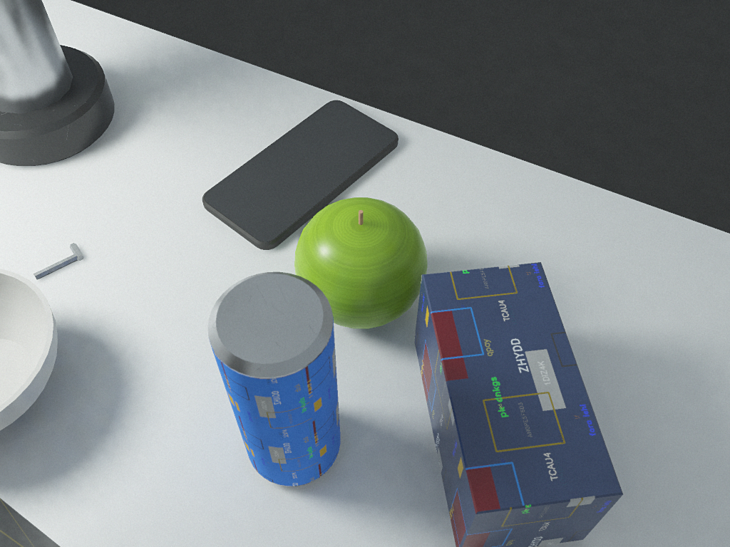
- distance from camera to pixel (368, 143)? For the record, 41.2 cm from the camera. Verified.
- 41.2 cm.
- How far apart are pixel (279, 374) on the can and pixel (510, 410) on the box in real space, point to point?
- 9.2 cm.
